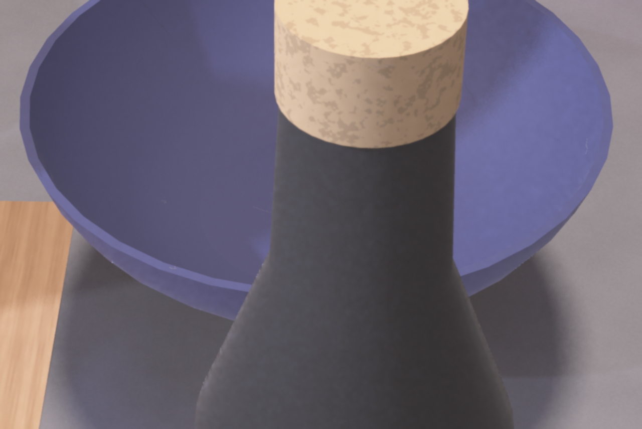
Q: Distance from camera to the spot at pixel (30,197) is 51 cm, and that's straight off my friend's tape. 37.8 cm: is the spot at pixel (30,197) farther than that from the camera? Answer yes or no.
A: Yes
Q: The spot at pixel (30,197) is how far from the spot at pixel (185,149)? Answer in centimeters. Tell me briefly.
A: Straight line: 4.6 cm.
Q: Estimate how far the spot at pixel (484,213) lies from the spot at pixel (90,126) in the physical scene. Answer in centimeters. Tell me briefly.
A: Straight line: 11.1 cm.
